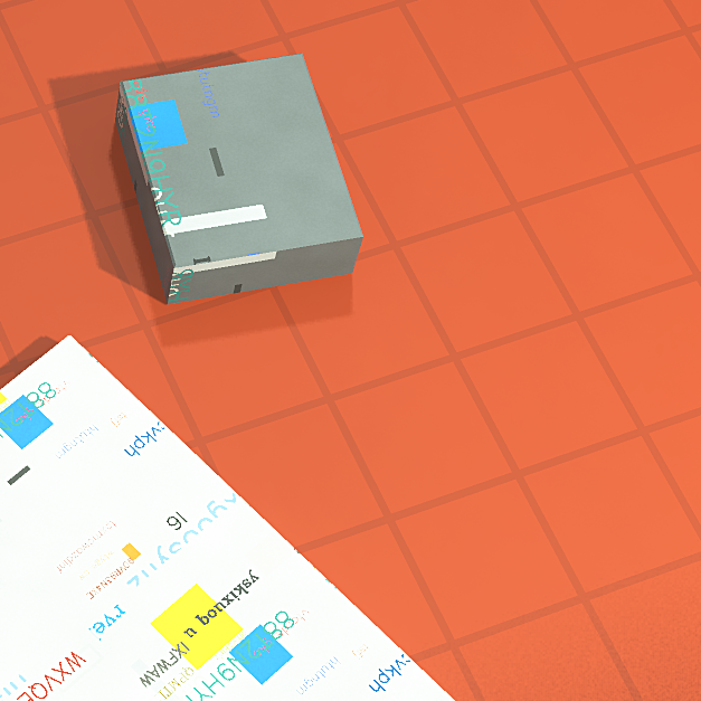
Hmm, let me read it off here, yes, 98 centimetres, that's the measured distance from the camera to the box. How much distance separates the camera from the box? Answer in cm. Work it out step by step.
Distance = 98.0 cm (your figure)
There's nothing to calculate: the depth is 98.0 cm.
